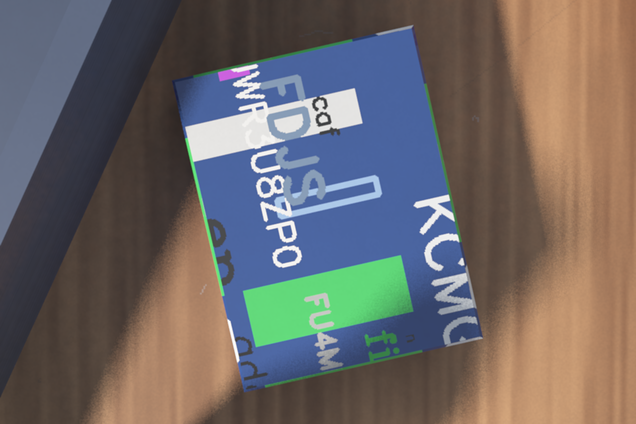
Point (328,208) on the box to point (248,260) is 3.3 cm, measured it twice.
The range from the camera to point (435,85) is 38.4 cm.
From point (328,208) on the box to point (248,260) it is 3.3 cm.
